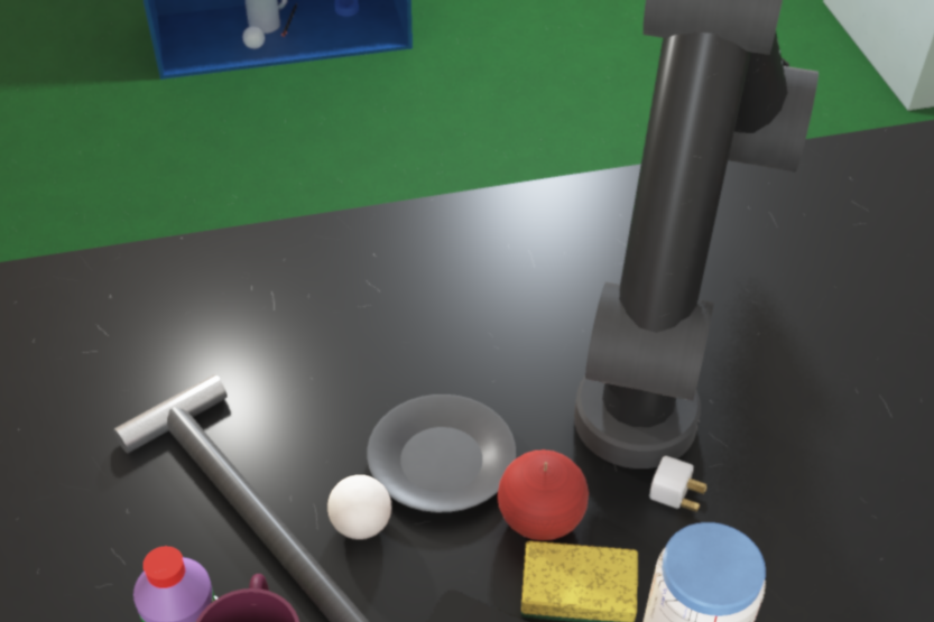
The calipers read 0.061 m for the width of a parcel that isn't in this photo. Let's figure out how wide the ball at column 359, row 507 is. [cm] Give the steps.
Depth ≈ 107.2 cm
Opposite edges: (327, 507), (390, 507)
Size in pixels = 390 - 327 = 63 px
Focal length ≈ 1220 px
Physical size = depth * size in pixels / focal length = 107.2 * 63 / 1220 = 5.5 cm
